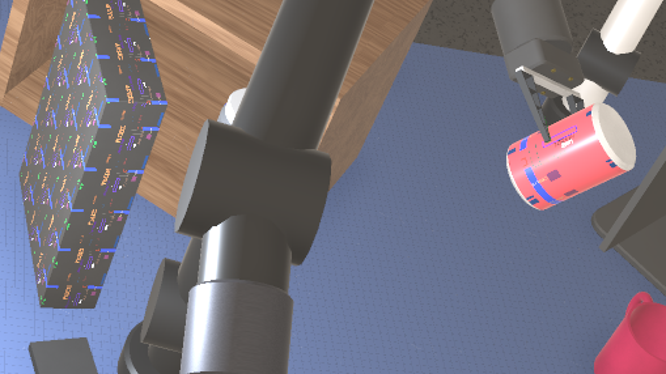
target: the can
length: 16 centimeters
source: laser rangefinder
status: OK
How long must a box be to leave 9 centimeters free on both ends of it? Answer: 34 centimeters
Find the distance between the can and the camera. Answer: ~188 centimeters
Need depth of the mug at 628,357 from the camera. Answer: ~196 centimeters
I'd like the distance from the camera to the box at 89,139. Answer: ~167 centimeters
